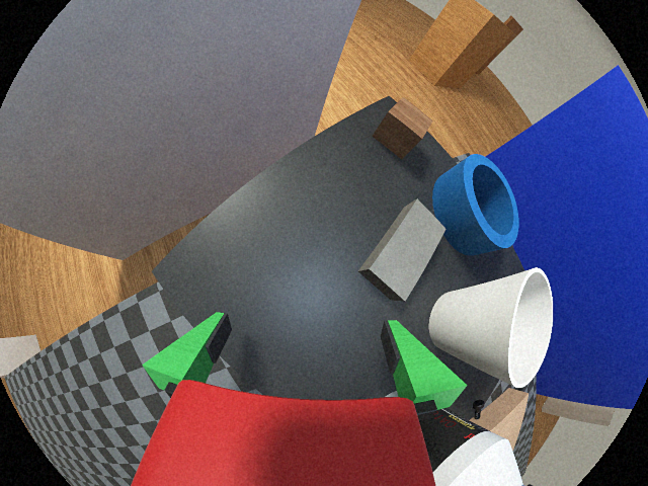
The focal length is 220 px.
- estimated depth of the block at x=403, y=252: 0.16 m
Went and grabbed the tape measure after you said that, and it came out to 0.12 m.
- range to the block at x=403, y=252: 0.12 m
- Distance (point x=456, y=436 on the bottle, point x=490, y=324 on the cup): 0.057 m
